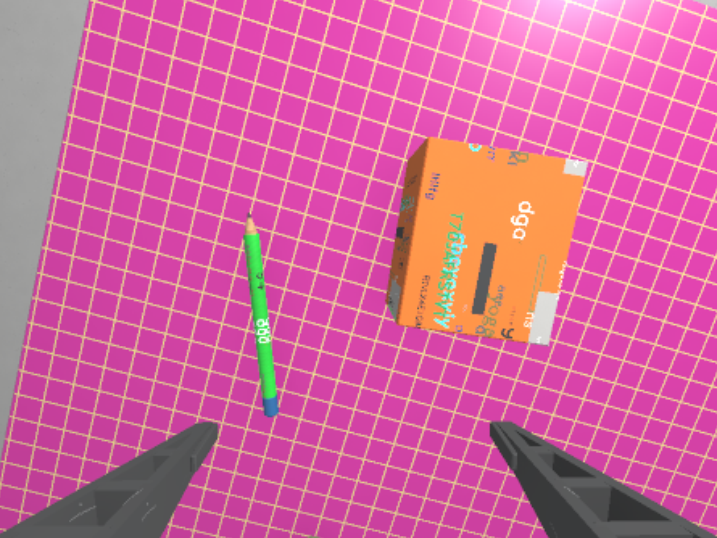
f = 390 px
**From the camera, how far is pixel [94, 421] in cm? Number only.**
29

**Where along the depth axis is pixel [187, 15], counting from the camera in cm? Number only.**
26.5

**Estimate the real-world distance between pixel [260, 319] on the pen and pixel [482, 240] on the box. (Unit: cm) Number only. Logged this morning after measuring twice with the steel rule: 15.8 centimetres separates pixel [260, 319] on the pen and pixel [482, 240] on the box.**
15.8

